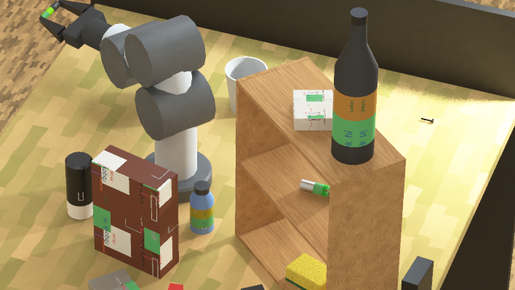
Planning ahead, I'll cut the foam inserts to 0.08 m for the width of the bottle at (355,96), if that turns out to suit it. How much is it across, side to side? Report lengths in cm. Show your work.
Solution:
Depth: about 419.5 cm
Endpoints: (334, 85), (377, 87)
Apparent size = sqrt((377 - 334)^2 + (87 - 85)^2) = 43 px
Focal length: about 2440 px
Physical size = depth * apparent size / focal length = 419.5 * 43 / 2440 = 7.4 cm
